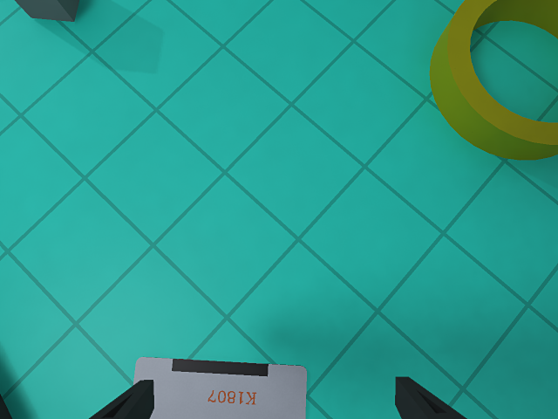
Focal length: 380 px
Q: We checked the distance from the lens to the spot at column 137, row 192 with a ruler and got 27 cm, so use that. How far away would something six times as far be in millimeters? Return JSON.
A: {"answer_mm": 1620}
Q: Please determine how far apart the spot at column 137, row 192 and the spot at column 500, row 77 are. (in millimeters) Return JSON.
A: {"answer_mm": 285}
